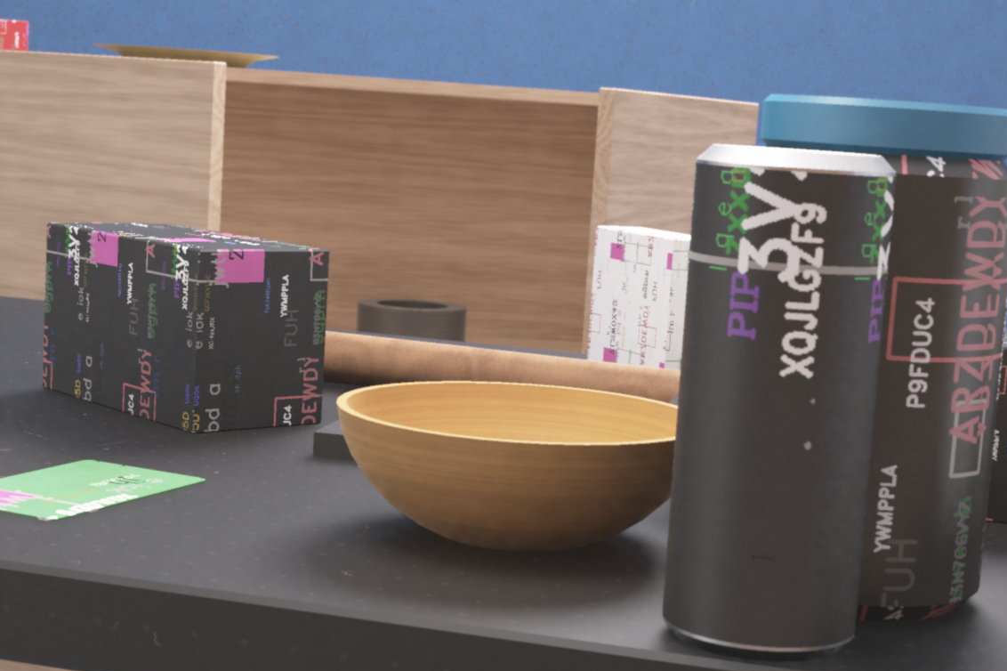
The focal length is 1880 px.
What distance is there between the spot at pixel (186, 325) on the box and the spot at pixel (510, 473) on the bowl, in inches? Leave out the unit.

9.8

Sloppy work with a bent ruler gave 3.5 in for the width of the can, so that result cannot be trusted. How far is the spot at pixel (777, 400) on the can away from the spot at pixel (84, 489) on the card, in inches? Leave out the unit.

10.9

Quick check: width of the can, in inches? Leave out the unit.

2

